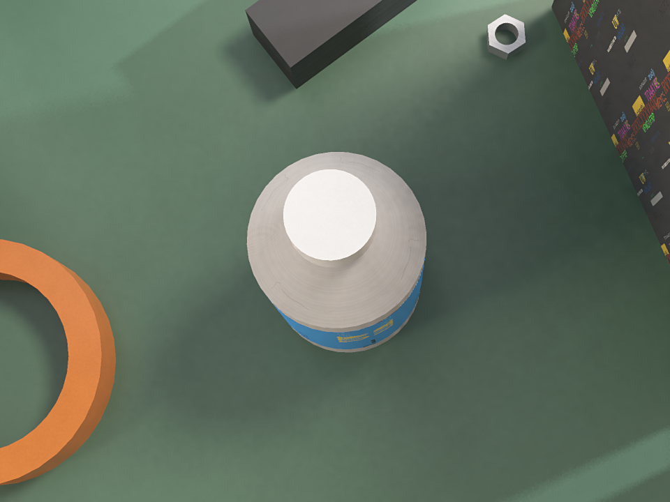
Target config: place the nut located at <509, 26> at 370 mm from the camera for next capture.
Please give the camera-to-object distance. Roughly 500 mm from the viewpoint.
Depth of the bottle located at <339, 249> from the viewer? Around 356 mm.
